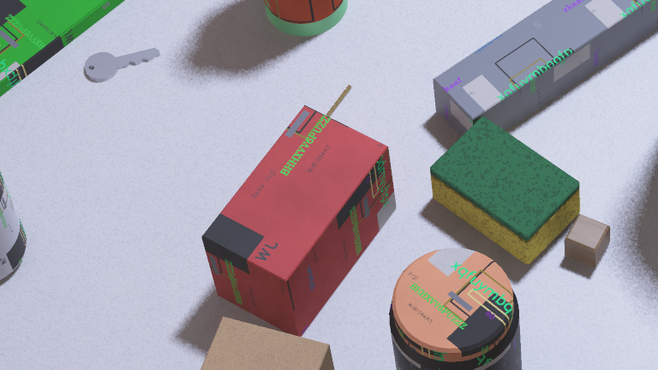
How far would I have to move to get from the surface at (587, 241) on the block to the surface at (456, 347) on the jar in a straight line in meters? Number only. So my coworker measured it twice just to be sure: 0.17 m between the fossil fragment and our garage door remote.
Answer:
0.19
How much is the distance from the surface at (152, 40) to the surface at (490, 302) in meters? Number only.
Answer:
0.41
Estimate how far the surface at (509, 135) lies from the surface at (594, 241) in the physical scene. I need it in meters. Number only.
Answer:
0.09
